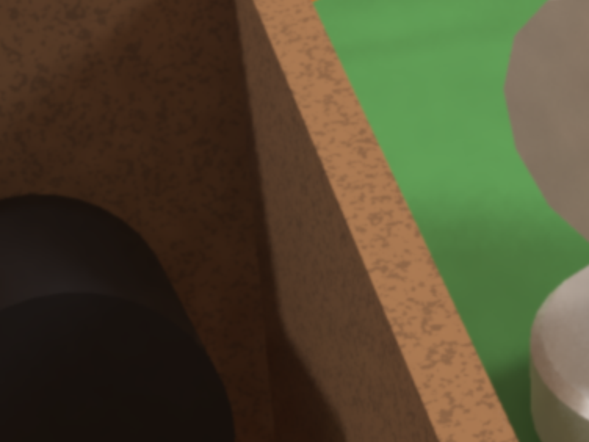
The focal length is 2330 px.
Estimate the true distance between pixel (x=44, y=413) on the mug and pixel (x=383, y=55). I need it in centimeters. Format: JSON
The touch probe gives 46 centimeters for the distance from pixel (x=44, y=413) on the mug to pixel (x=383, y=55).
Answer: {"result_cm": 46}
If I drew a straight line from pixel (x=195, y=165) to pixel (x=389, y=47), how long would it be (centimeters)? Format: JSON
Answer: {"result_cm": 35.5}
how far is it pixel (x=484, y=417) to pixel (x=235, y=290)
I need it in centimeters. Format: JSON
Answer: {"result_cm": 22.8}
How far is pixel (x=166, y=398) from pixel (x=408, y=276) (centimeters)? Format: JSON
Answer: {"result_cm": 8.7}
